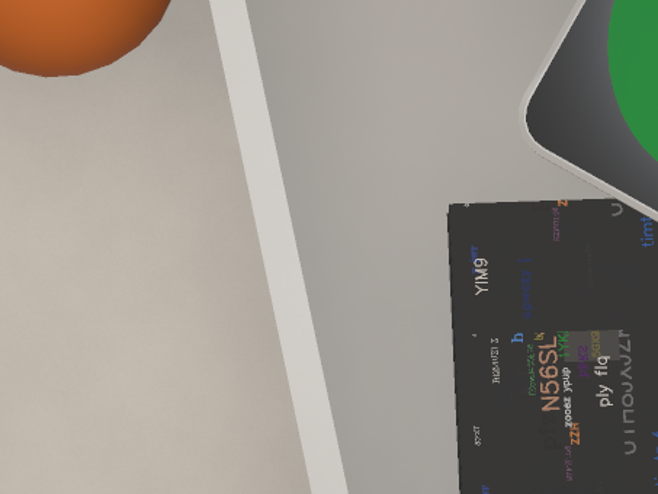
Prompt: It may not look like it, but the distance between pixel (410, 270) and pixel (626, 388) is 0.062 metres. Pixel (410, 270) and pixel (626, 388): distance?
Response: 0.062 metres

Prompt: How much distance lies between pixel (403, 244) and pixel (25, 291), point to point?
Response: 0.087 metres

